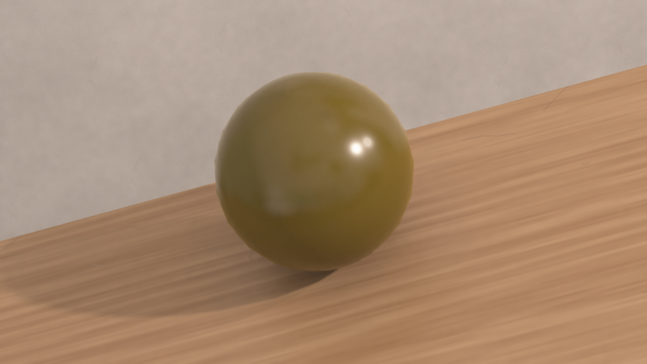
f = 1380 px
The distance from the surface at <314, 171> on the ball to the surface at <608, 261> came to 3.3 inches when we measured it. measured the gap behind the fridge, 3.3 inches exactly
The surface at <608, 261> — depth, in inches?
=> around 14.6 inches
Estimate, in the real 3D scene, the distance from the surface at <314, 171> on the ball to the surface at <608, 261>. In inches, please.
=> 3.3 inches
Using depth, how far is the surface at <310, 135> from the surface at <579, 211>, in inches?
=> around 3.3 inches
